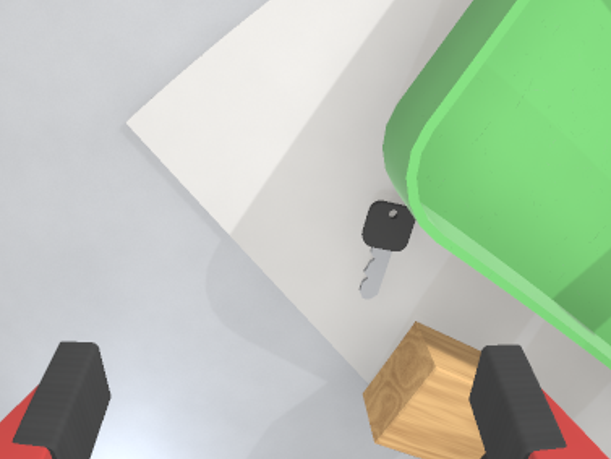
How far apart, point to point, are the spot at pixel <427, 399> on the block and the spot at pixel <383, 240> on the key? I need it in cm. around 6.8 centimetres
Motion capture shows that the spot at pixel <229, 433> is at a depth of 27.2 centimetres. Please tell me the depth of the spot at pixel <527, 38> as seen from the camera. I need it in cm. around 20.2 centimetres
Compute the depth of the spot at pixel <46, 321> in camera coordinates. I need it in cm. around 23.9 centimetres
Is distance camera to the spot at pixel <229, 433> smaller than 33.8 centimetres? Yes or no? yes
